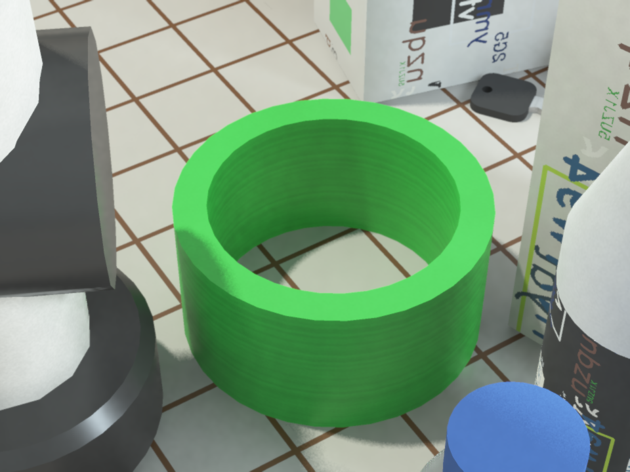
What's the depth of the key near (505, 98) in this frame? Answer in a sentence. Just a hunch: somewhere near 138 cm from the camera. The camera sees the key near (505, 98) at a depth of 50 cm.
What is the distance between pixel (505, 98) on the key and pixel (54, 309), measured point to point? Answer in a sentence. Between pixel (505, 98) on the key and pixel (54, 309), the distance is 22 cm.
